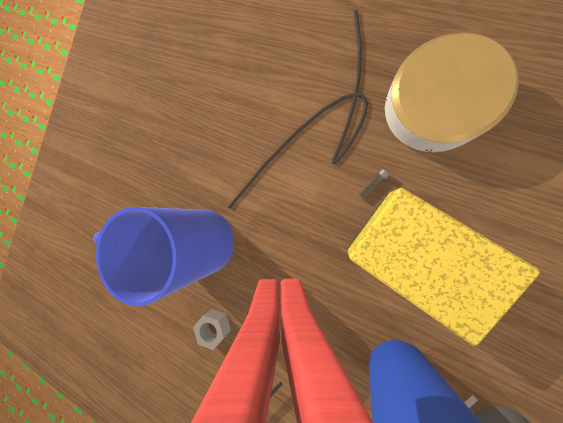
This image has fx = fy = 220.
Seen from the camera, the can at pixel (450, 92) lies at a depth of 0.17 m.
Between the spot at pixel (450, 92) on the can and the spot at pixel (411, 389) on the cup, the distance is 0.21 m.
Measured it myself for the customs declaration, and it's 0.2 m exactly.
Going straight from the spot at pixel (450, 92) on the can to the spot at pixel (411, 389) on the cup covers 0.2 m.
